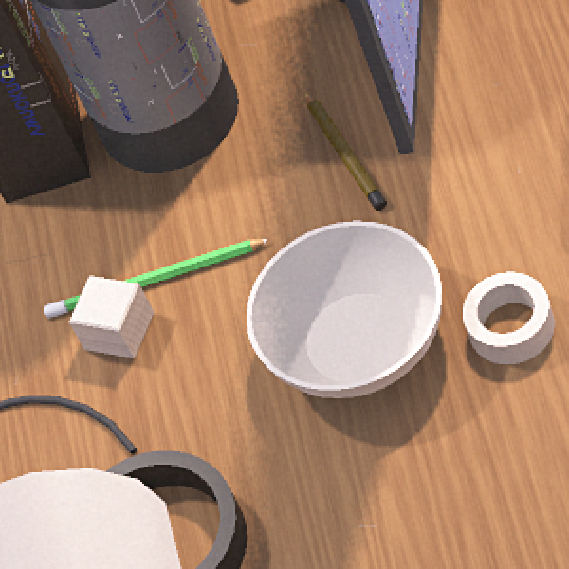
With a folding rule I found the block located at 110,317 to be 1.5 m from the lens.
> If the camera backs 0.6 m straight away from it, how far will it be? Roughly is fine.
2.1 m
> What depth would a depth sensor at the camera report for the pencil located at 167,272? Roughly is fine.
~1.5 m
